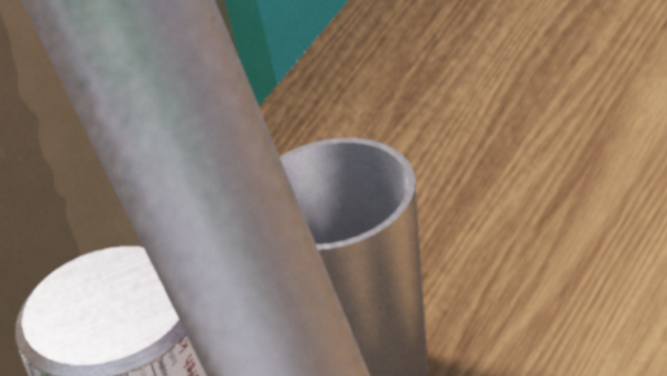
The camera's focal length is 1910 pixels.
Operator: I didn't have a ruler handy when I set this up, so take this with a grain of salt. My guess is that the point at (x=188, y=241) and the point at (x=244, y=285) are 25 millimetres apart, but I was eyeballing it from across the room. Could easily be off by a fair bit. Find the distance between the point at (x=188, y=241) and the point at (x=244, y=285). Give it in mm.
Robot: It's about 20 millimetres.
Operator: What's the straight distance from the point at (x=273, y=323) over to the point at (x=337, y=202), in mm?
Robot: Close to 337 millimetres.
